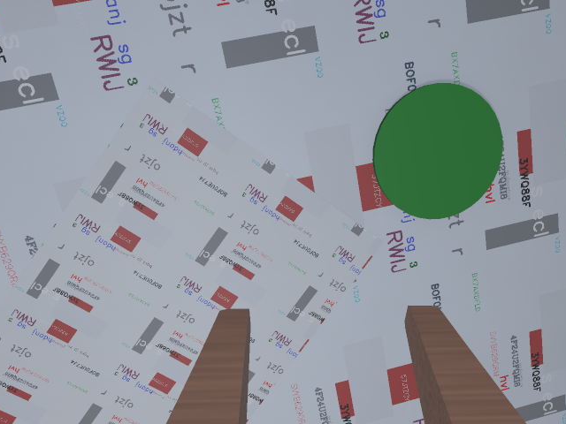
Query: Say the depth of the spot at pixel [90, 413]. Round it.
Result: 15 inches or so.
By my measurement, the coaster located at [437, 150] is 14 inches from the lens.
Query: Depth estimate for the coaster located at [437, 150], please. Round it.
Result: 14 inches from the camera.
